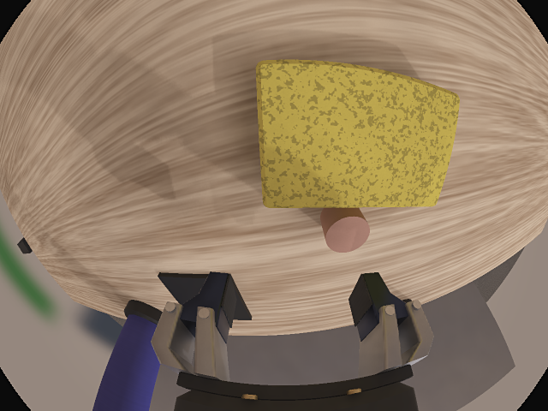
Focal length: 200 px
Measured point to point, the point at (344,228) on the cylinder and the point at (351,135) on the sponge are 5 centimeters apart.
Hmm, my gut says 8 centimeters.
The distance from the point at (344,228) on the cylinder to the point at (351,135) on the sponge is 5 centimeters.
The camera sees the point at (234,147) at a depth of 10 centimeters.
